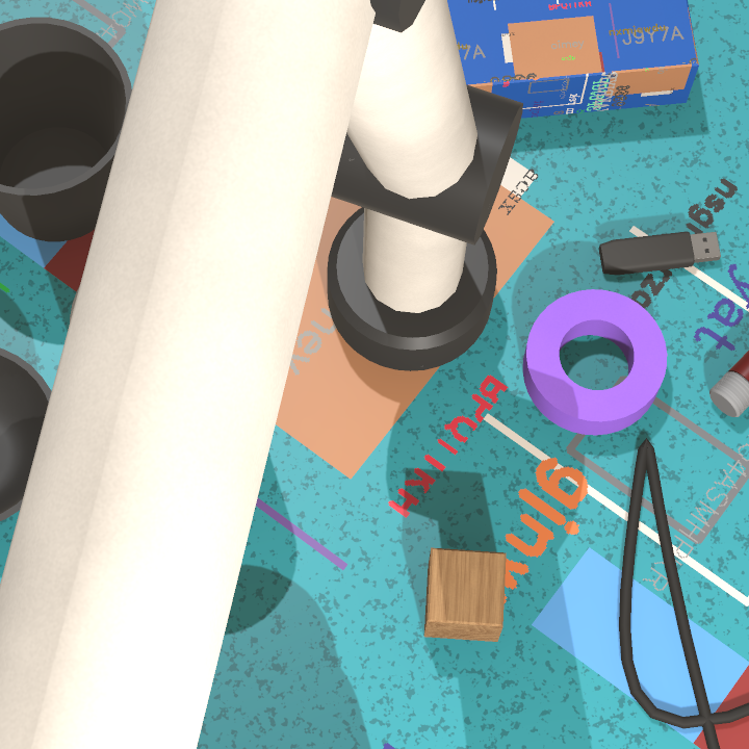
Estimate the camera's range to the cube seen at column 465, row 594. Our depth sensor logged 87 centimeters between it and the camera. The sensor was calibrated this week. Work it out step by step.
Depth = 87.0 cm (as stated)
No estimate is needed, so the answer is 87.0 cm.
